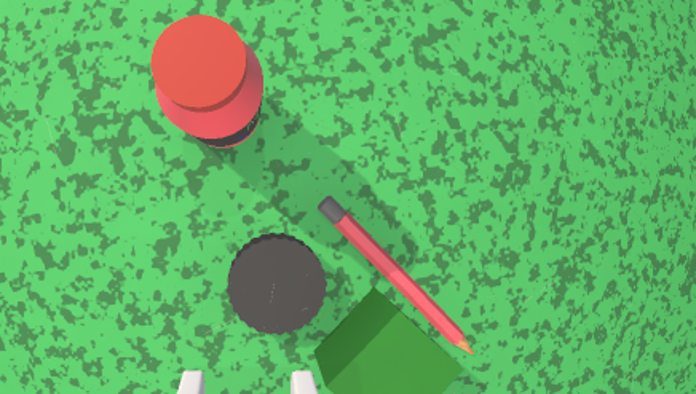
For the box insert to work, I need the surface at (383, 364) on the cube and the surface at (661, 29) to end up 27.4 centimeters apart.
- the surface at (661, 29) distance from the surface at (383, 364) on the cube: 33 centimeters
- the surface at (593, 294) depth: 31.8 centimeters
